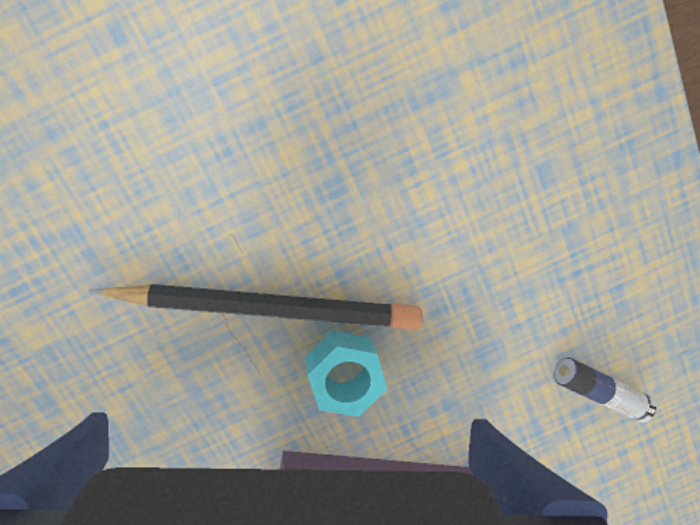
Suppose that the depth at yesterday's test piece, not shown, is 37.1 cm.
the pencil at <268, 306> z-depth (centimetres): 22.4
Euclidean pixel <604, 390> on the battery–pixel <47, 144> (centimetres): 27.3
